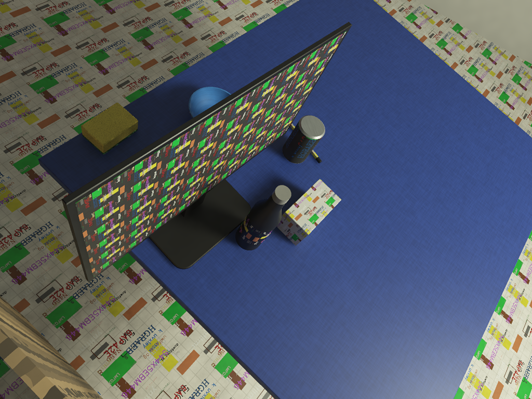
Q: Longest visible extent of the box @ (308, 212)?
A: 14.7 centimetres.
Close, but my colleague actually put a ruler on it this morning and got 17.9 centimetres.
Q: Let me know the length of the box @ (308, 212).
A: 17.9 centimetres.
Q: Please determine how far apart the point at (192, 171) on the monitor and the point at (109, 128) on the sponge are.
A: 42.1 centimetres.
